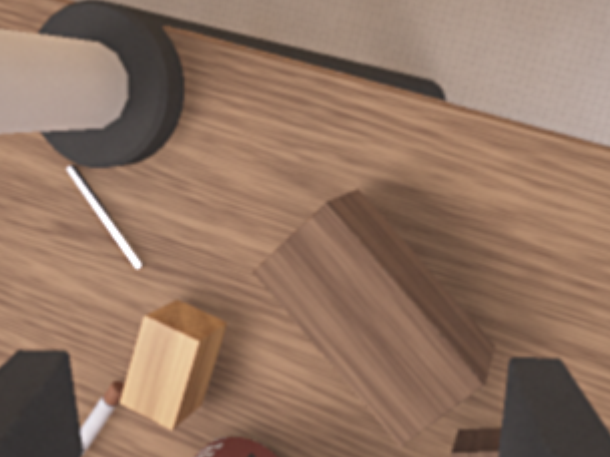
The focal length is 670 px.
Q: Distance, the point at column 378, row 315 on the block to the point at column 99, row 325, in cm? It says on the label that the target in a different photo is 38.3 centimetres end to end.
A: 19.6 centimetres
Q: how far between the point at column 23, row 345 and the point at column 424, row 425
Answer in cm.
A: 26.9 centimetres
